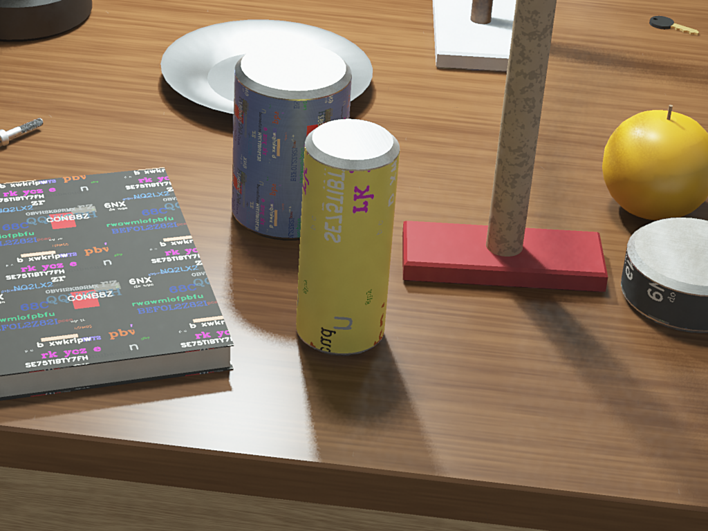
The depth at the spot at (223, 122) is 47.6 inches.
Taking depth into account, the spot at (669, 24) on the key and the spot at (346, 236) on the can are 21.9 inches apart.
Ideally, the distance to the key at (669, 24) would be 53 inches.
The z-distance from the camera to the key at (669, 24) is 54.5 inches.
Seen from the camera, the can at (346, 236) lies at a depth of 36.7 inches.
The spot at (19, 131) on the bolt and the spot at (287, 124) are 9.3 inches apart.
